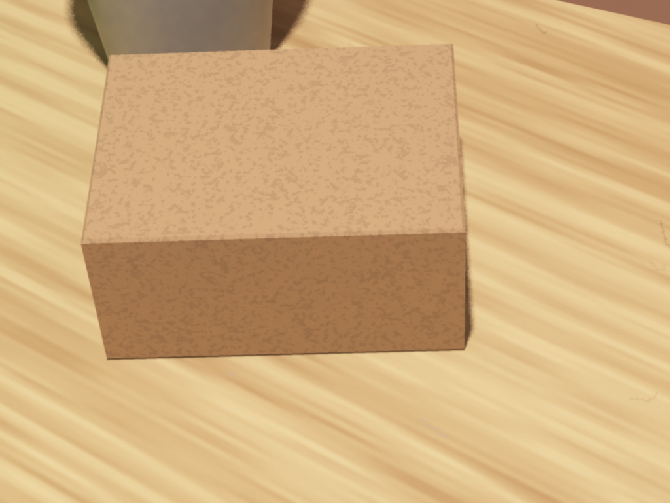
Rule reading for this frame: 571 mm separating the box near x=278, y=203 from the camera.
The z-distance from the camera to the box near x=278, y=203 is 571 mm.
